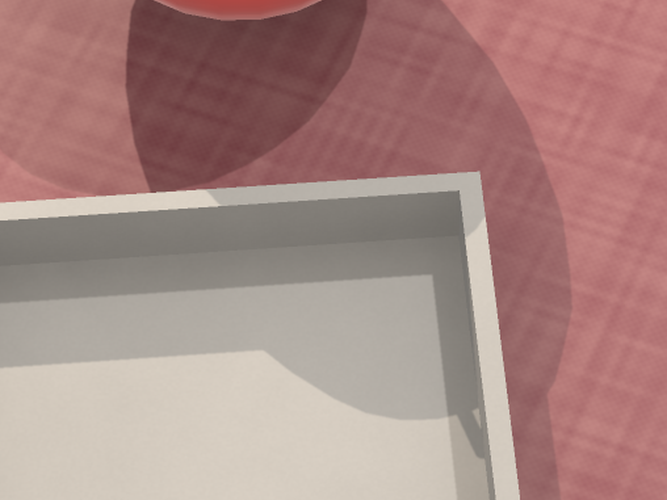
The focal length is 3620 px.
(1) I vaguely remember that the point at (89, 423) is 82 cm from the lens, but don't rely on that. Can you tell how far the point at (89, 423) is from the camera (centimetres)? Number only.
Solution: 64.9
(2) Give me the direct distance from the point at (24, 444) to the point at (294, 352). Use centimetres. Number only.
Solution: 5.2
